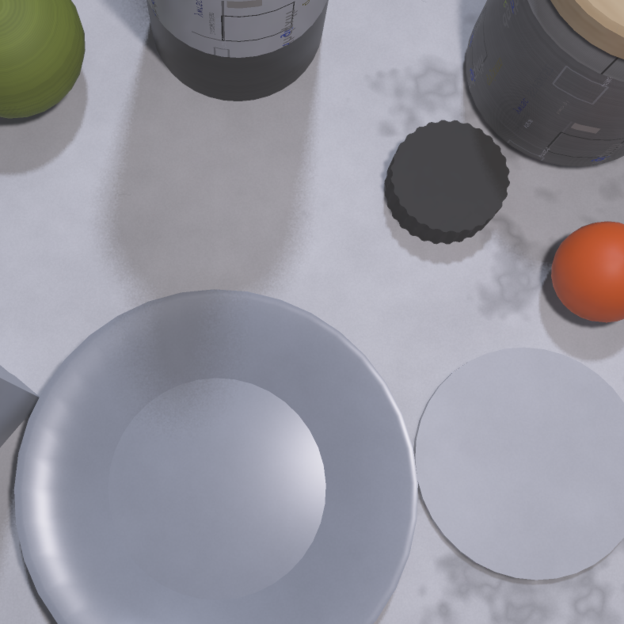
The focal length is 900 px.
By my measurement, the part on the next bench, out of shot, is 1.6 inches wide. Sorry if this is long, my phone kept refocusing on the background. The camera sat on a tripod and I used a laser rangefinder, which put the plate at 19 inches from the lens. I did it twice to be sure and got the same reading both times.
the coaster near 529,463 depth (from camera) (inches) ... 19
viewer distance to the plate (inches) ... 19
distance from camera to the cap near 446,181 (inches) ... 19.5
